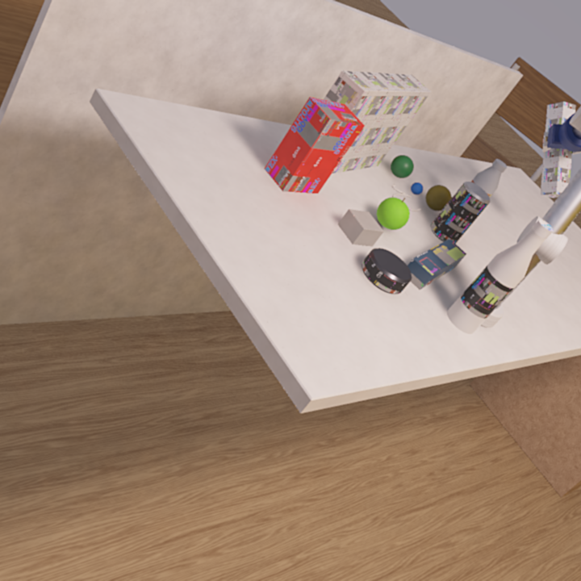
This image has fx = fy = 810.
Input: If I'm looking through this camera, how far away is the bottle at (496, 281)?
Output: approx. 4.4 ft
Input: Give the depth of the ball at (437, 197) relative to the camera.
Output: approx. 5.7 ft
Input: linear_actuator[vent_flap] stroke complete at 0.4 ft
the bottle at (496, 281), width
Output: approx. 0.2 ft
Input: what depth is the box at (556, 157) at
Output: approx. 6 ft
